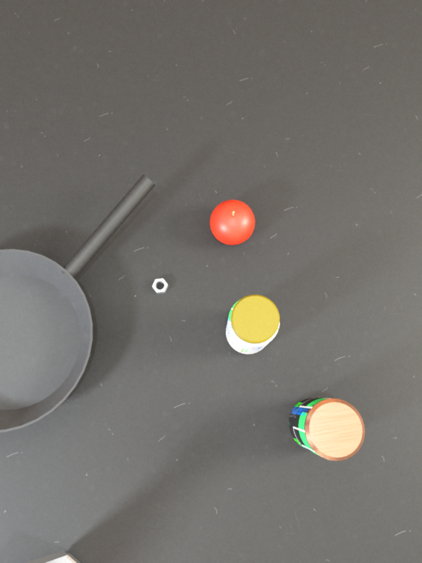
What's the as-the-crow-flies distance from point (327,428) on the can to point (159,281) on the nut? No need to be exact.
Roughly 30 centimeters
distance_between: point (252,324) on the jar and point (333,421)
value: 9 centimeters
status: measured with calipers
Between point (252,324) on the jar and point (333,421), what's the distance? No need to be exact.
9 centimeters
